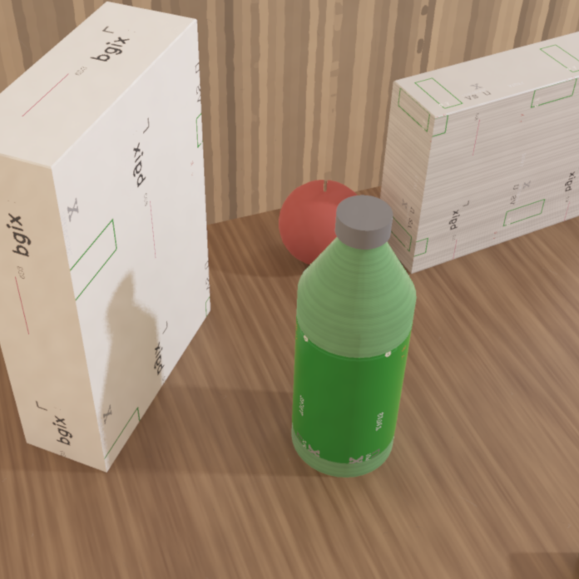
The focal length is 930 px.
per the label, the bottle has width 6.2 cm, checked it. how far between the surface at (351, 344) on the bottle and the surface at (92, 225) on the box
14.8 cm.

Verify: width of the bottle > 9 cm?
No.

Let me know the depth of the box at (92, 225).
46.7 cm.

